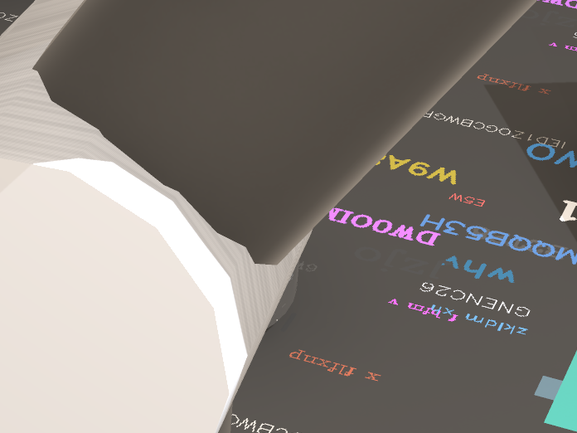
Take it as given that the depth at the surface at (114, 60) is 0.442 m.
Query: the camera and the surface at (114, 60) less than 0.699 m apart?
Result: Yes
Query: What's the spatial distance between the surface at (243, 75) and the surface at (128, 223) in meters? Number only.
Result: 0.04
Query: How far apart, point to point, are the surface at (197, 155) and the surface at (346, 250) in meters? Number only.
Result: 0.429
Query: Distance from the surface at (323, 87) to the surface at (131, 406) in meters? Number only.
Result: 0.088
